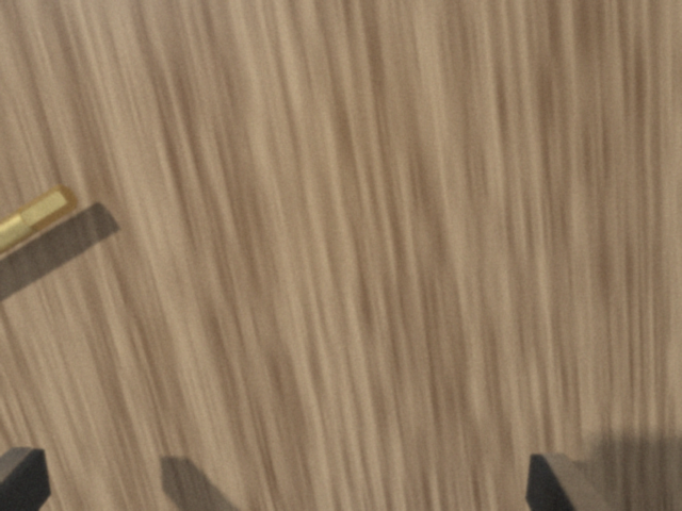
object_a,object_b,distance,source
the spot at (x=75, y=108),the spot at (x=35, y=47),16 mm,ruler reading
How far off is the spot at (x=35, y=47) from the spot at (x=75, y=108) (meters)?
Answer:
0.016 m
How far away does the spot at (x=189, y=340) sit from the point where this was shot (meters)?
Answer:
0.146 m
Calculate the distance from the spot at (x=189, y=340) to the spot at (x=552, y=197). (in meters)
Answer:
0.103 m
